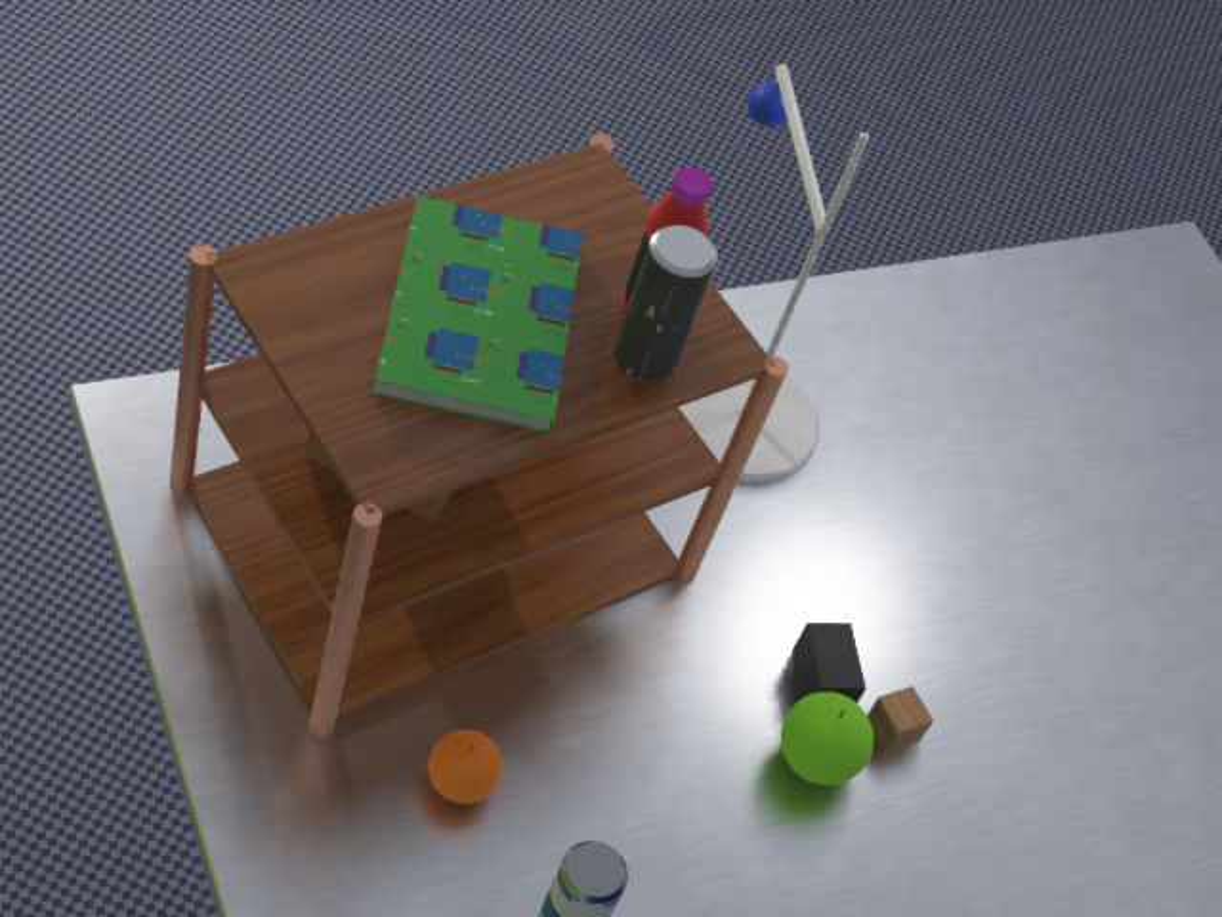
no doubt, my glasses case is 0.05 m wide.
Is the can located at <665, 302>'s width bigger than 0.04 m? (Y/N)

Y

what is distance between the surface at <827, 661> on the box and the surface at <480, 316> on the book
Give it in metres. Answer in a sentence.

Between the surface at <827, 661> on the box and the surface at <480, 316> on the book, the distance is 0.47 m.

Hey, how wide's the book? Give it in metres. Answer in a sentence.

Width-wise, the book comes in at 0.14 m.

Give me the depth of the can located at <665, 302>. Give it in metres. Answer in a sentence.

The distance from the camera to the can located at <665, 302> is 1.56 m.

